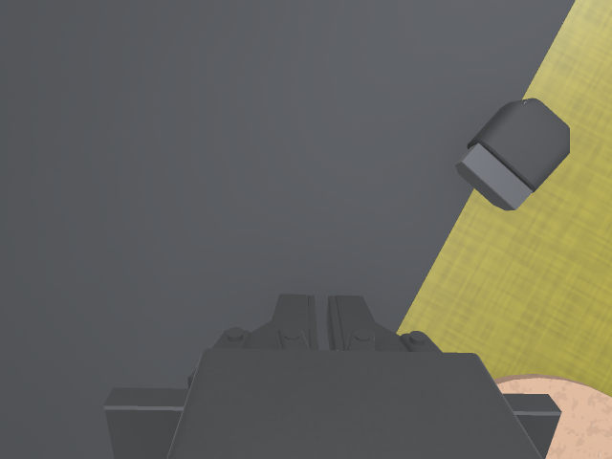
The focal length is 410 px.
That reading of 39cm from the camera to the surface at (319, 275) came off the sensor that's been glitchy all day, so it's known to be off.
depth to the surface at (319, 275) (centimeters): 14
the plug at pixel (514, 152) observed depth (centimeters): 13
